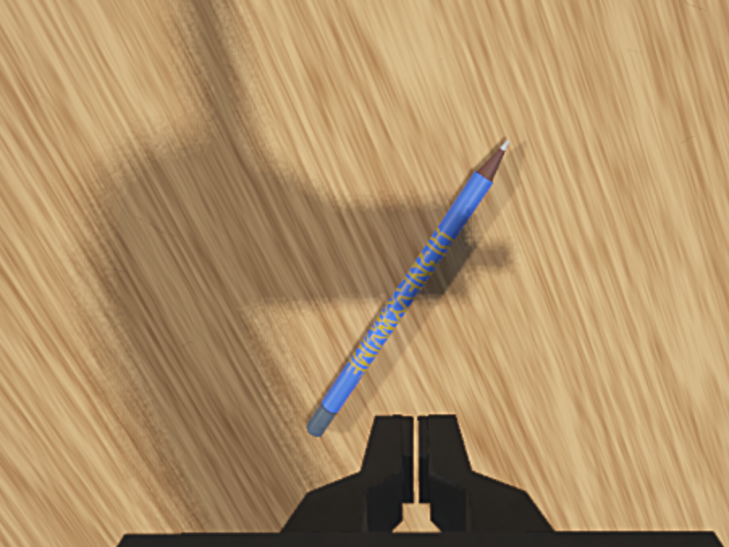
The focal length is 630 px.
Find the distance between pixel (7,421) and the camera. Roughly 10.6 inches
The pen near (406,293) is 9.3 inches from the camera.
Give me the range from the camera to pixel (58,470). Roughly 10.9 inches
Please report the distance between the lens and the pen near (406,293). 9.3 inches
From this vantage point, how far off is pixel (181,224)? Roughly 9.4 inches
